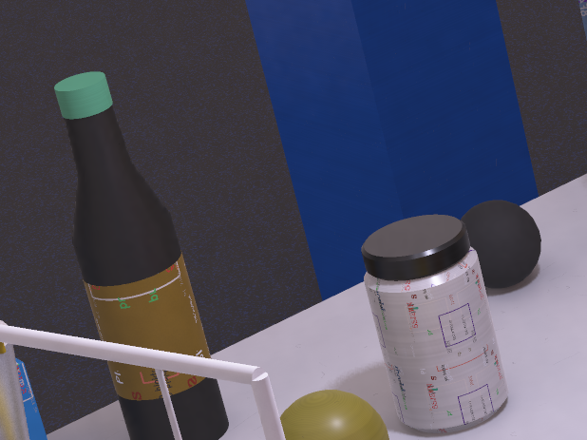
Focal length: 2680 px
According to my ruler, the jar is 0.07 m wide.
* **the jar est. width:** 0.07 m.
